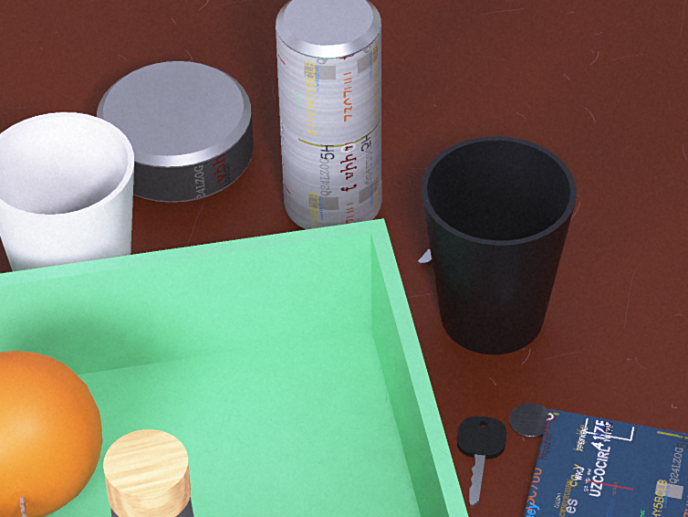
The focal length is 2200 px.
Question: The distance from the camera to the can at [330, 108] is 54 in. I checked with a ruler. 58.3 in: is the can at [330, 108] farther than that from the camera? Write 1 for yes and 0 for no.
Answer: 0

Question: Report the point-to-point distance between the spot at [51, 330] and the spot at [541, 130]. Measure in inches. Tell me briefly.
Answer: It comes to 15.4 in.

